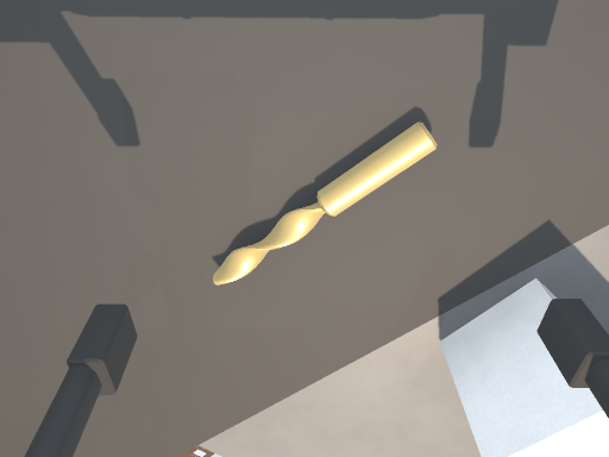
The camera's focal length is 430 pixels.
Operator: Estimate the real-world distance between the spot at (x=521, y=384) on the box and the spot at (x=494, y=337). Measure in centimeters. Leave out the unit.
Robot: 2.3
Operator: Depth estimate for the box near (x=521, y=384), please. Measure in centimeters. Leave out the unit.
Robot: 14.8
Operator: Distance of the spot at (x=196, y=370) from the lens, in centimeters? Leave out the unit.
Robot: 19.6
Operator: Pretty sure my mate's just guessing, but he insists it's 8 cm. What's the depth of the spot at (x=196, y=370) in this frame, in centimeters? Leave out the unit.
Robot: 19.6
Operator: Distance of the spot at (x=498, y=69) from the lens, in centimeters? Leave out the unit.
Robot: 12.7
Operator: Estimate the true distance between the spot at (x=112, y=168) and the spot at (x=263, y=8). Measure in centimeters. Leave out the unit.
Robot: 7.1
